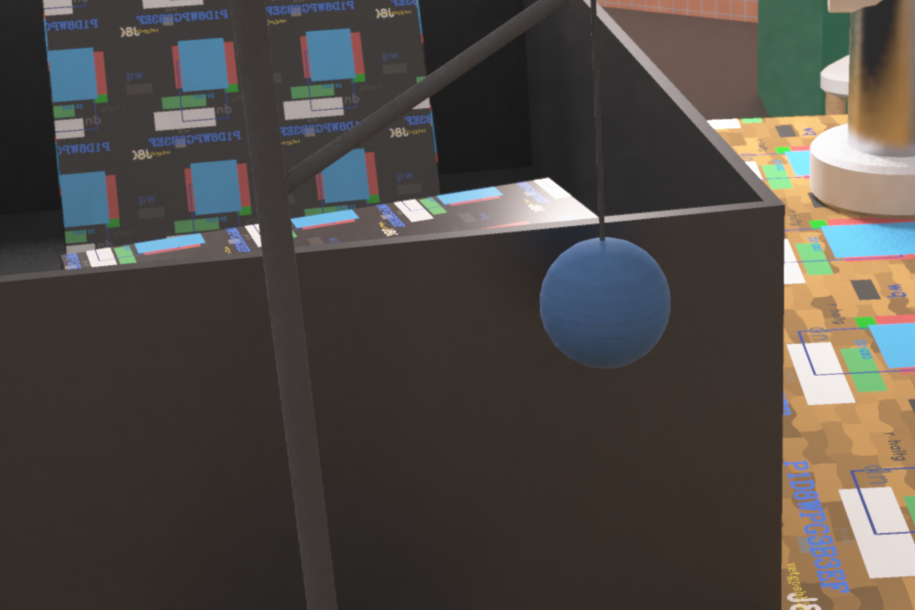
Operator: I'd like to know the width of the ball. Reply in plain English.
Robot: Width-wise, the ball comes in at 0.041 m.
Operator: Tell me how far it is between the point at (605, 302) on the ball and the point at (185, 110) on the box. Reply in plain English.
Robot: The straight-line distance between the point at (605, 302) on the ball and the point at (185, 110) on the box is 0.491 m.
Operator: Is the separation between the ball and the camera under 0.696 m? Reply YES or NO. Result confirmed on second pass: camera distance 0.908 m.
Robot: NO.
